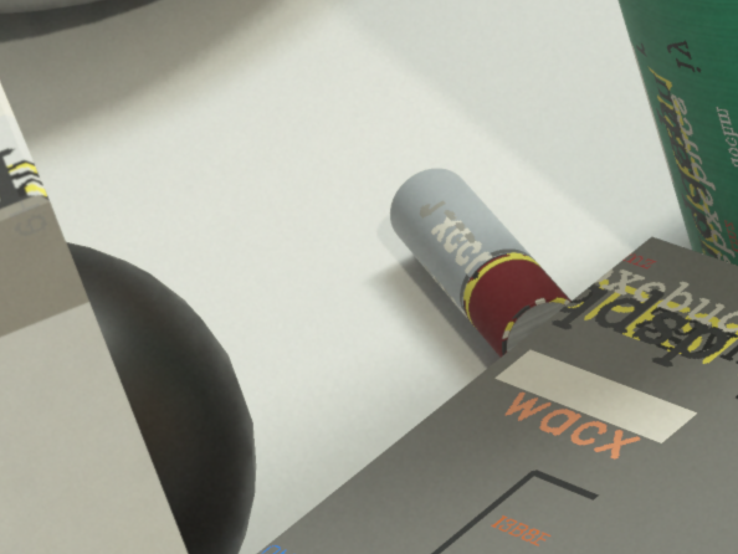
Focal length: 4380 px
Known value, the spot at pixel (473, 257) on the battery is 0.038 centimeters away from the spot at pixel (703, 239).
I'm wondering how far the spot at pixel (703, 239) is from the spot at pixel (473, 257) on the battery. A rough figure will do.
Roughly 4 centimeters. The 0.038 centimeters figure must have the wrong number or unit.
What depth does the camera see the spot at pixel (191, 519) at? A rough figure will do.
Roughly 63 centimeters
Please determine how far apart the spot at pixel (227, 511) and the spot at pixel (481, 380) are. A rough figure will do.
Roughly 4 centimeters
